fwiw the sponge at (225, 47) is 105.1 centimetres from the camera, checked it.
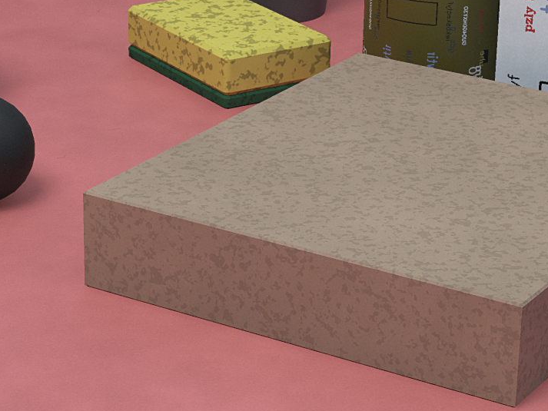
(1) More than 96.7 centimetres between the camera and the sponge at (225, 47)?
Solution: yes
